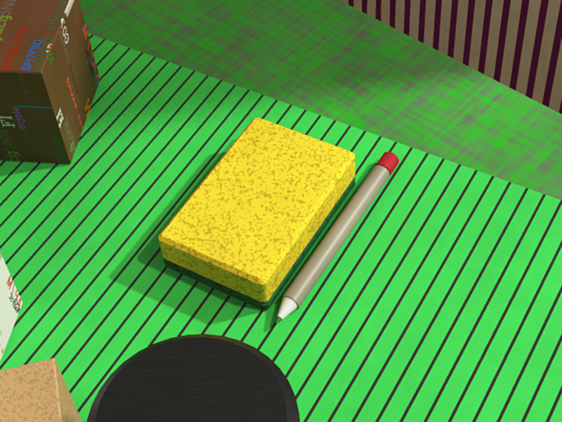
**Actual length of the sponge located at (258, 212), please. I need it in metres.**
0.098 m.

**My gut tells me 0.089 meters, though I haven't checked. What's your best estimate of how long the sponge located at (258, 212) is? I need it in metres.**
0.098 m.

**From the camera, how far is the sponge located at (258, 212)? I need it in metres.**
0.52 m.

